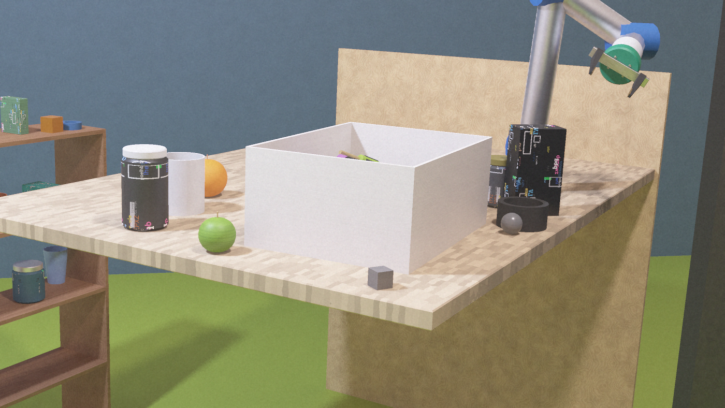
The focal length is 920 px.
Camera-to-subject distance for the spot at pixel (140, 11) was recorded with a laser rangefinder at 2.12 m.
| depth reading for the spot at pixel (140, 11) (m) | 2.12 |
